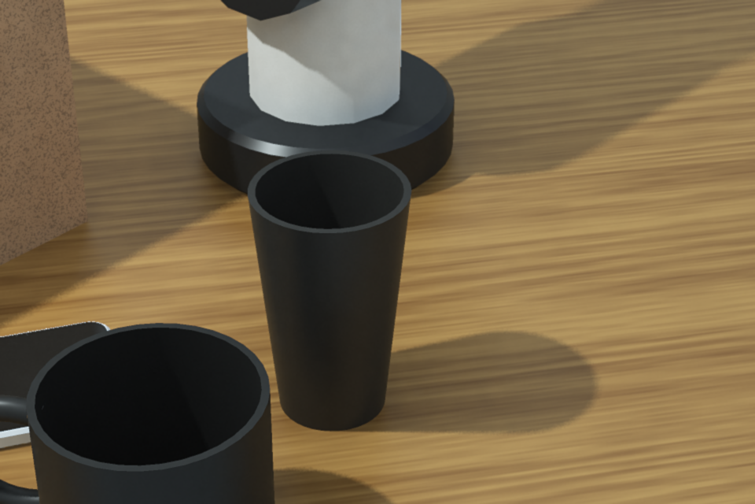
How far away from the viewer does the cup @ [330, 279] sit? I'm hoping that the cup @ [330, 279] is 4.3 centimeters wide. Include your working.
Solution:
Real size ~ 5.5 cm
Edge pixels: (261, 281), (397, 298)
Size in pixels = sqrt((397 - 261)**2 + (298 - 281)**2) = 137 px
Focal length ~ 1600 px
Distance = focal length * real size / size in pixels = 1600 * 5.5 / 137 = 64.2 cm
